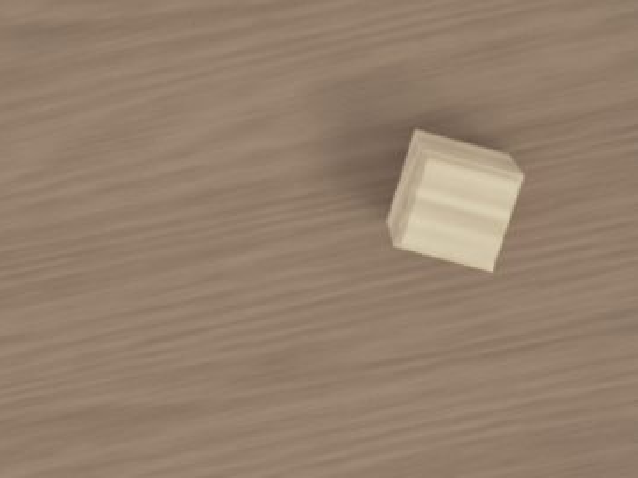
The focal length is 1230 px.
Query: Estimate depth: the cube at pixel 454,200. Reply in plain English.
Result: Depth: 0.25m.
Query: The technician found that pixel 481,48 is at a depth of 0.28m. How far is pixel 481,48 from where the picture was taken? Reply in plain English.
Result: Depth: 0.28m.
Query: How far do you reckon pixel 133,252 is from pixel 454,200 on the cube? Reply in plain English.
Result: 0.079m
